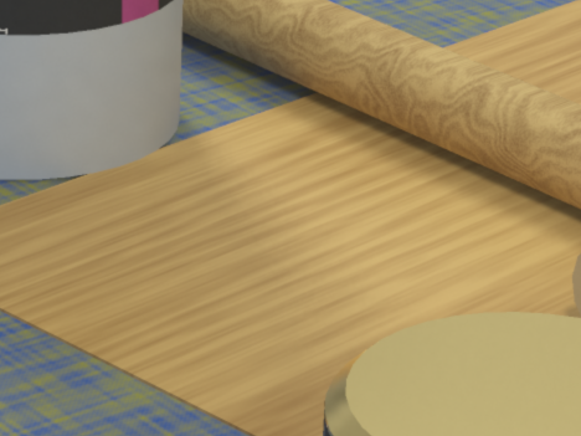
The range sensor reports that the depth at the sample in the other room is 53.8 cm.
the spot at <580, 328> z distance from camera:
61.3 cm.
